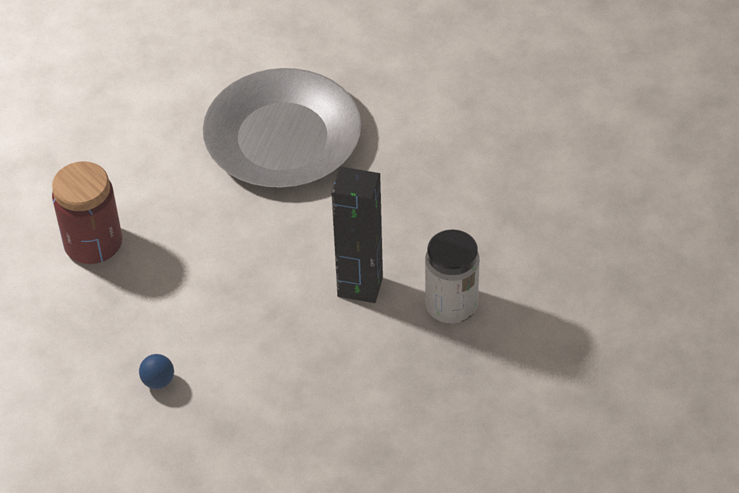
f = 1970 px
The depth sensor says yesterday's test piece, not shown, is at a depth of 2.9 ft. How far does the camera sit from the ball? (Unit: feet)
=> 7.1 ft
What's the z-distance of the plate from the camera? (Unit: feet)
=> 8 ft
